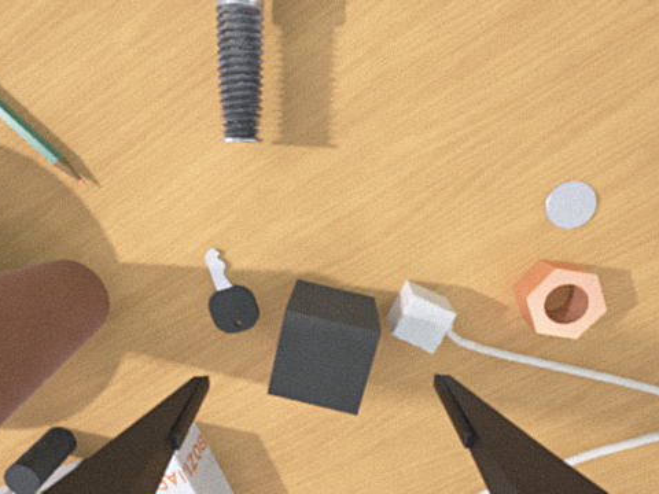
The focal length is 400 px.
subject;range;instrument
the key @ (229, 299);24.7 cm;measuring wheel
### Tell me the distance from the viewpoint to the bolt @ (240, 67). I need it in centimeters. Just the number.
19

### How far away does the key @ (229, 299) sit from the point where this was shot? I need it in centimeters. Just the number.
24.7

